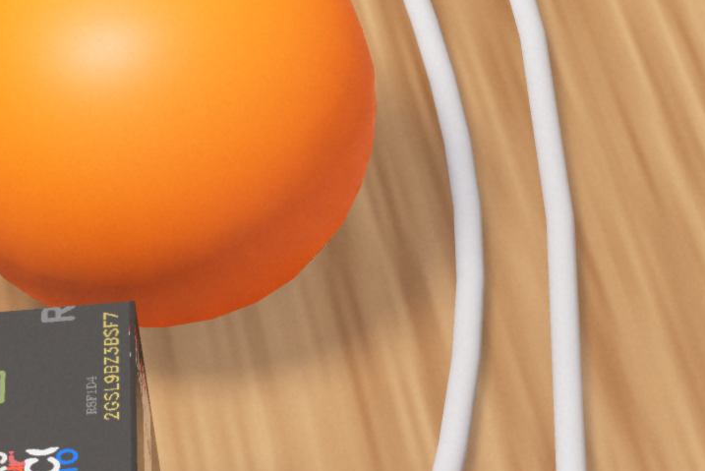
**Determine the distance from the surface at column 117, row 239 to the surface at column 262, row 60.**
approx. 4 cm

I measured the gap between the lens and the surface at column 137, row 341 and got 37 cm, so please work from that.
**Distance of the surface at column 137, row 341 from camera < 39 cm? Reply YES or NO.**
YES

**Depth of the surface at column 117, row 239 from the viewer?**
approx. 40 cm

